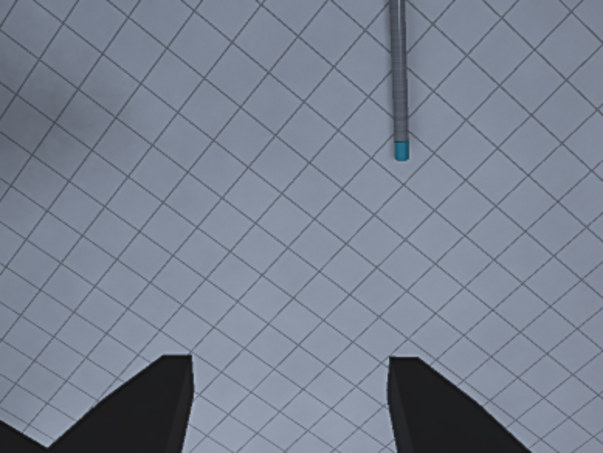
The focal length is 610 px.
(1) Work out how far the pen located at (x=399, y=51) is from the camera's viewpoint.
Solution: ~0.363 m
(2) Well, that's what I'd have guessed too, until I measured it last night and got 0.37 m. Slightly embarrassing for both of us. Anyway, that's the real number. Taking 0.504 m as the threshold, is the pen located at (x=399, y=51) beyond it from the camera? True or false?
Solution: false
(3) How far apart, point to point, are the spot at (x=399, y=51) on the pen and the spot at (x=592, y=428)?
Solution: ~0.348 m
